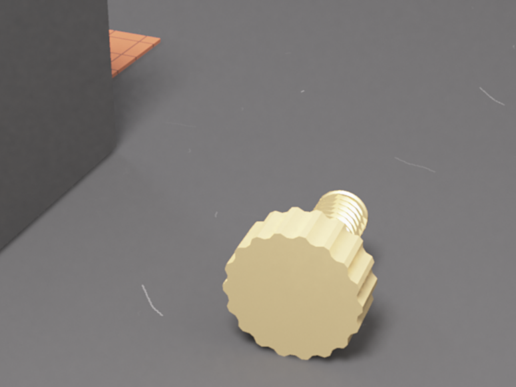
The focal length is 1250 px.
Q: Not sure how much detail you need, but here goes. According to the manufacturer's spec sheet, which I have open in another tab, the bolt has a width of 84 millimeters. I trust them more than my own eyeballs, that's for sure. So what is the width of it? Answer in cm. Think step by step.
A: Real span = 8.4 cm (your figure)
Answer: 8.4 cm
